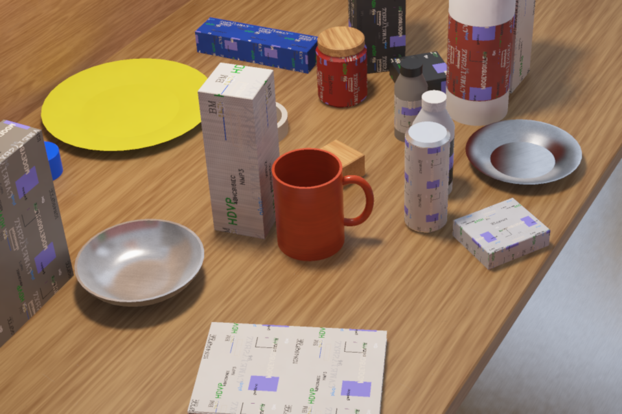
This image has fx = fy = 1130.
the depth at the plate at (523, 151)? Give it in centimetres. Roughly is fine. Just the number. 151
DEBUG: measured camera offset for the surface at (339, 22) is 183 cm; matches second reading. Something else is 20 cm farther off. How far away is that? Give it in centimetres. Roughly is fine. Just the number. 203
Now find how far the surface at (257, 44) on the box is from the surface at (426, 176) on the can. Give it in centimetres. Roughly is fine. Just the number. 49
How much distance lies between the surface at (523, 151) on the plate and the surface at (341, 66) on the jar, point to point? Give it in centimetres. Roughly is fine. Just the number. 28
